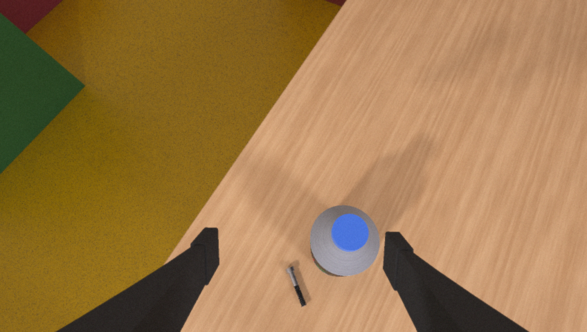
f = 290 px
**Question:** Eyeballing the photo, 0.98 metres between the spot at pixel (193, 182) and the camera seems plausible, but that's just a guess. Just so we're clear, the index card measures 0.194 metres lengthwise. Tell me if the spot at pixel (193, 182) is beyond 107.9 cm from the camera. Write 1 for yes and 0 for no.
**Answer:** 1

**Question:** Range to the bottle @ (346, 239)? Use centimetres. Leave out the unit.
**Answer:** 23.8

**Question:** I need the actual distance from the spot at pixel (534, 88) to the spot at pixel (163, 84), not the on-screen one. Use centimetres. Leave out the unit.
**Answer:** 149.5

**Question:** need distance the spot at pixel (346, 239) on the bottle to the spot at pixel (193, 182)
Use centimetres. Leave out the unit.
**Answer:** 114.4

